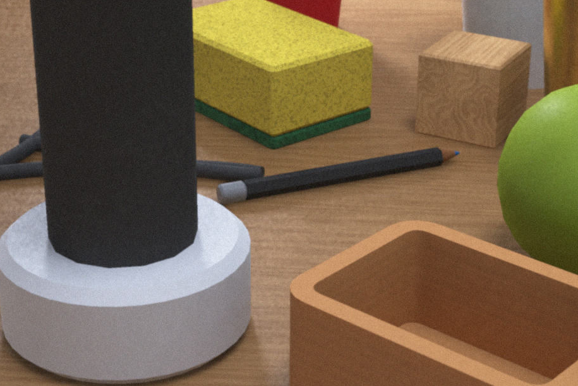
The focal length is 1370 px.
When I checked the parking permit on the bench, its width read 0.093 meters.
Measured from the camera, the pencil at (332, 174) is 0.577 meters away.
